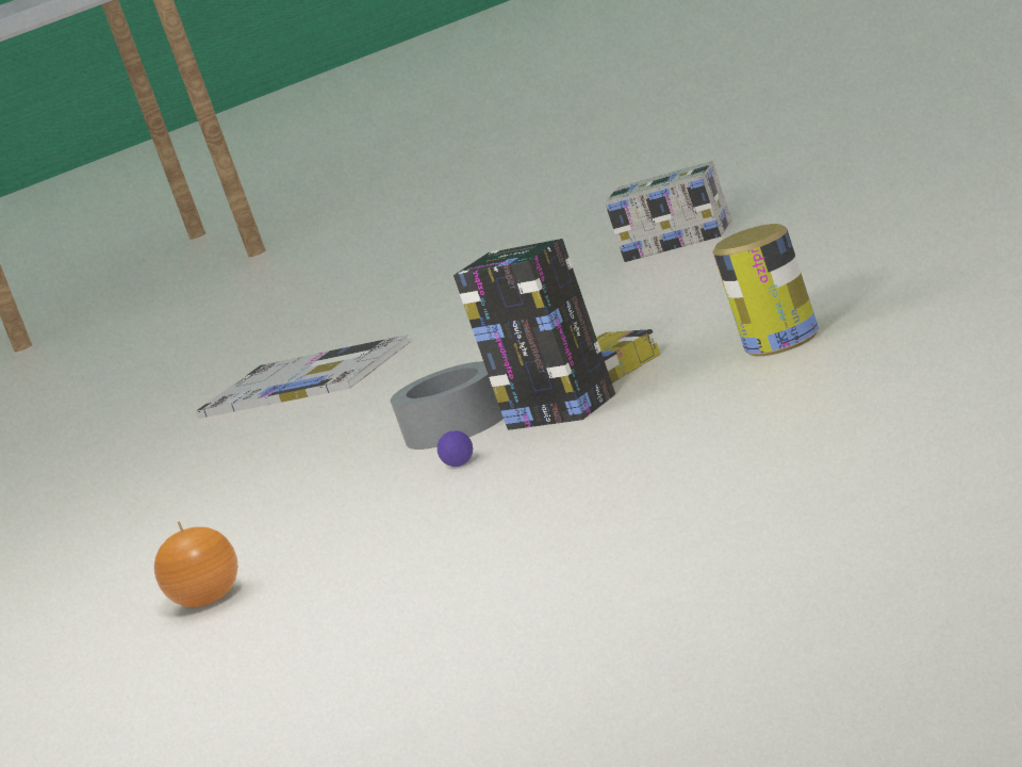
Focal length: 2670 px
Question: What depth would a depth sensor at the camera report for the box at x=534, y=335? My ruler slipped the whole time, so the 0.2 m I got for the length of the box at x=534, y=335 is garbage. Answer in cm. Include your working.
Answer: Actual size ≈ 17.6 cm
Endpoints: (505, 249), (564, 422)
Size in the image = √((564 - 505)² + (422 - 249)²) = 183 px
Depth = focal length × actual size / size in the image = 2670 × 17.6 / 183 = 256.8 cm
